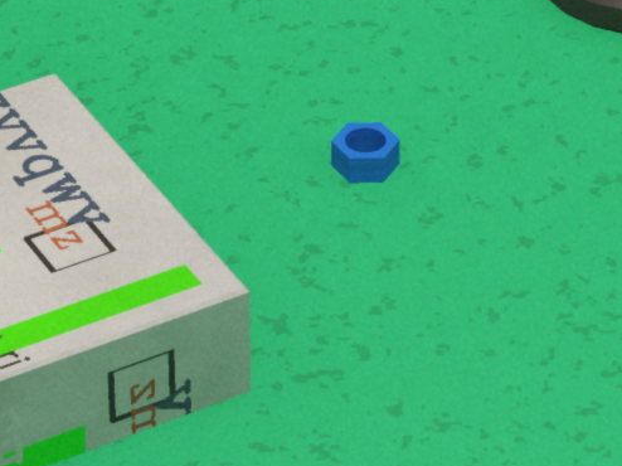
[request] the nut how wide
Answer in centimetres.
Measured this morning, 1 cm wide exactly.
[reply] That's given as 1 cm.
